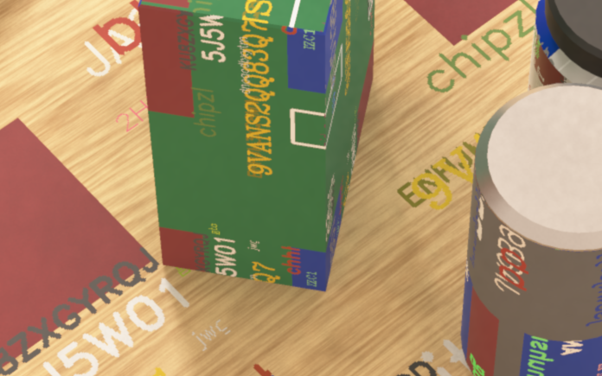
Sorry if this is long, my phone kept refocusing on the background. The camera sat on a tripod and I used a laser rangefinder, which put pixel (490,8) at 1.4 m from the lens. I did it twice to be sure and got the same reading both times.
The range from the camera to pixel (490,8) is 1.4 m.
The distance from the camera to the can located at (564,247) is 1.142 m.
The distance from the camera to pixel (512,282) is 1.18 m.
